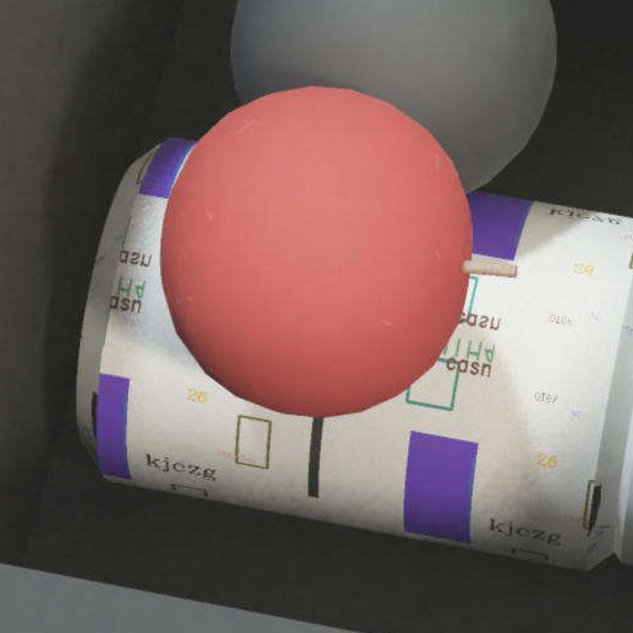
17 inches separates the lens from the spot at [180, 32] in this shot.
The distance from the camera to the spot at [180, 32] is 17 inches.
